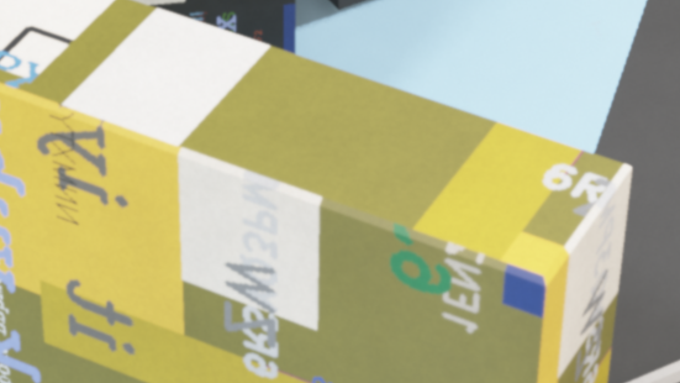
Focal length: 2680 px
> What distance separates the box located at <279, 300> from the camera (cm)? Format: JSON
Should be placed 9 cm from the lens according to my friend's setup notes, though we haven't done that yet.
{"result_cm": 35.2}
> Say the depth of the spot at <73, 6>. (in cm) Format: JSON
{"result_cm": 36.8}
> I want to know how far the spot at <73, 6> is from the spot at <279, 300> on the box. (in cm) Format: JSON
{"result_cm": 5.2}
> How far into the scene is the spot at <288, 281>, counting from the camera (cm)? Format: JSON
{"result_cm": 34.9}
